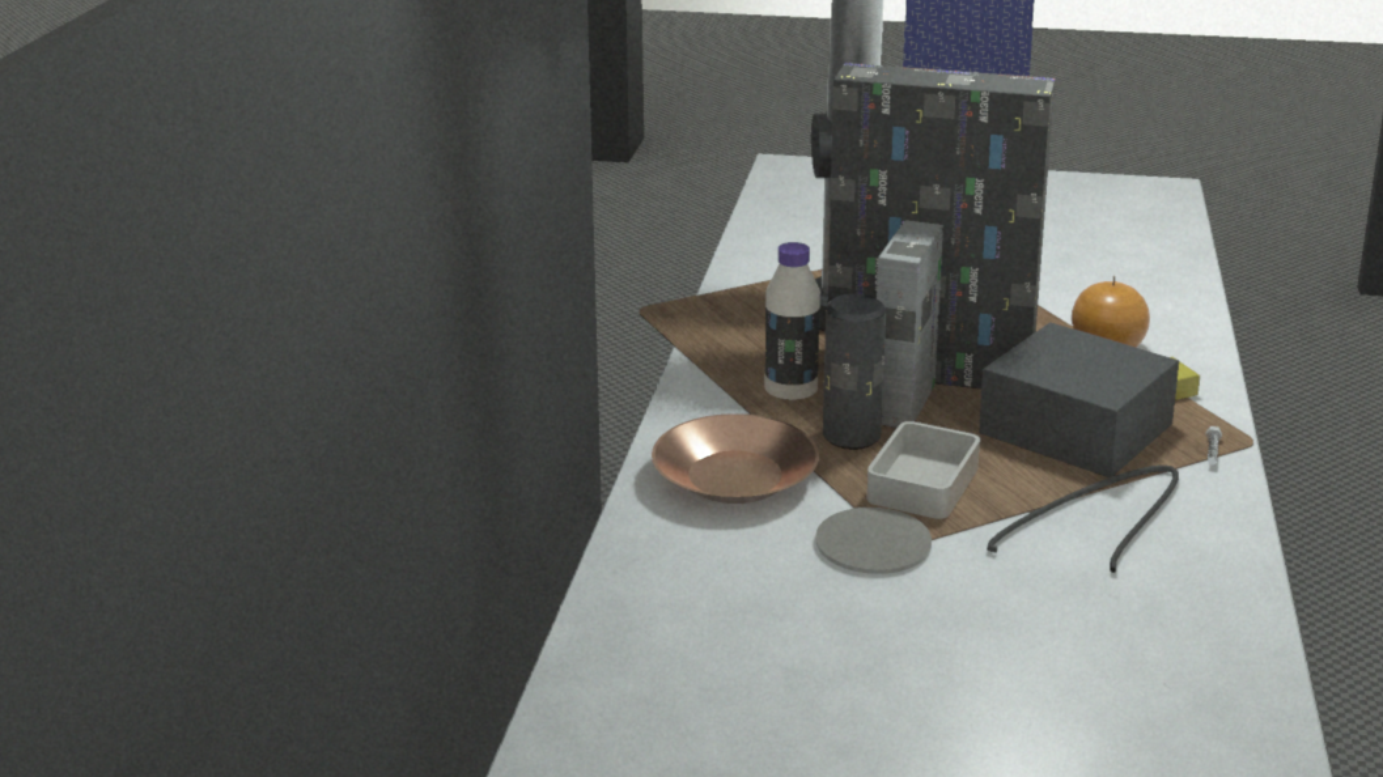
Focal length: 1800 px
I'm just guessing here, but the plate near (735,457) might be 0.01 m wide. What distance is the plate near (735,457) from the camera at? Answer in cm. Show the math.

Real span ≈ 14.5 cm
Endpoints: (652, 458), (818, 458)
Span in the image = 818 − 652 = 166 px
Depth = focal length × real span / span in the image = 1800 × 14.5 / 166 = 157.2 cm
